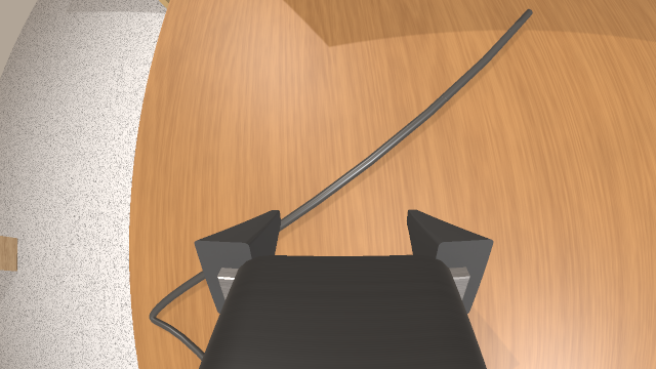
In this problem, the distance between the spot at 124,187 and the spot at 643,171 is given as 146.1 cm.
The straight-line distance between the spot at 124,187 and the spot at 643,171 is 146.1 cm.
